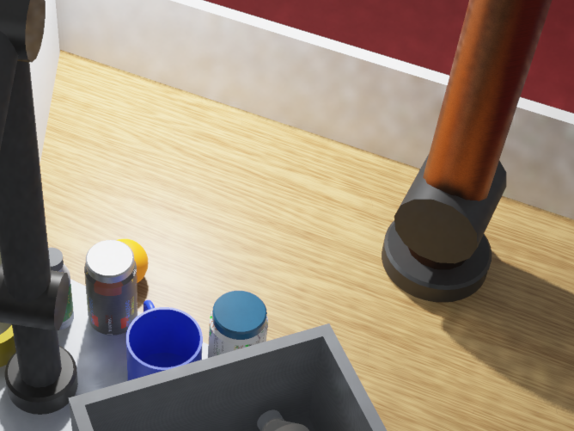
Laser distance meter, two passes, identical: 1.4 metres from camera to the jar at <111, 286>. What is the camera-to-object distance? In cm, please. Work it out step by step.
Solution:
Distance from the camera: about 140.0 cm (as stated)
Answer: 140.0 cm
